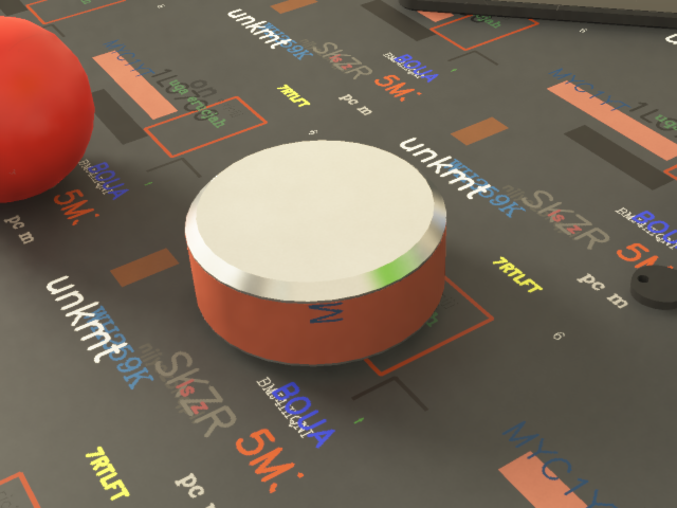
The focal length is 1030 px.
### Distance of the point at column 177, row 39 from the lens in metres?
~0.505 m

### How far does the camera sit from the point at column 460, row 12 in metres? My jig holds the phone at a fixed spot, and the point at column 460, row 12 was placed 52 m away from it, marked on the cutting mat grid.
It looks closer to 0.51 m, so I'd double-check that 52 m.

